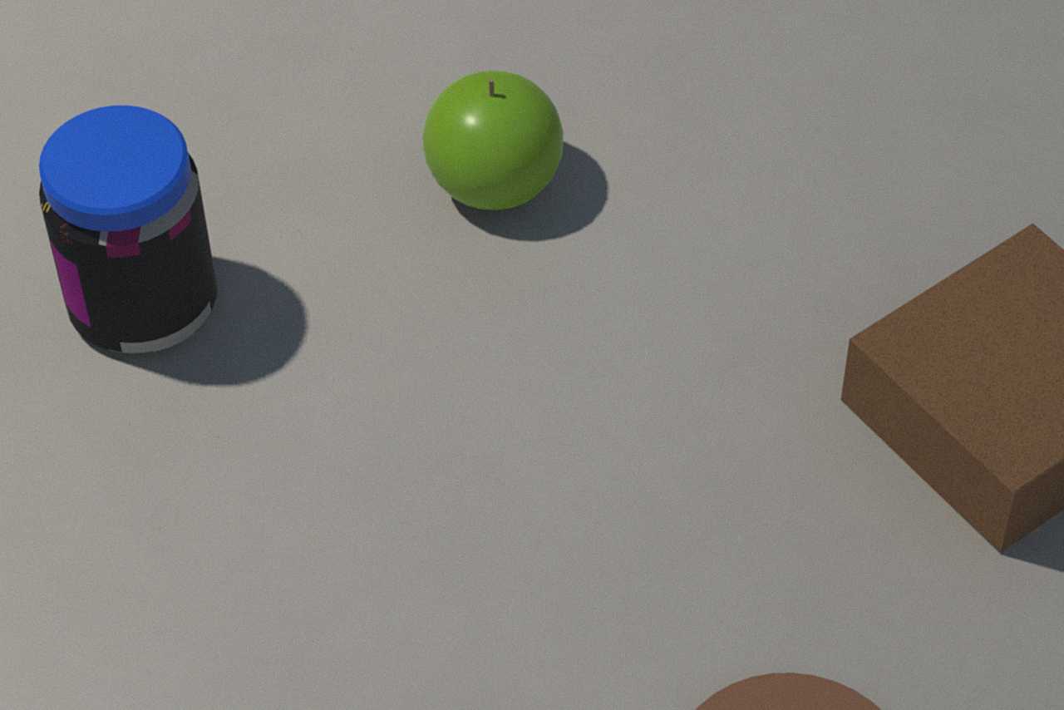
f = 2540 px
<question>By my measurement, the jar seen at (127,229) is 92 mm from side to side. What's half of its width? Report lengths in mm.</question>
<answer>46 mm</answer>
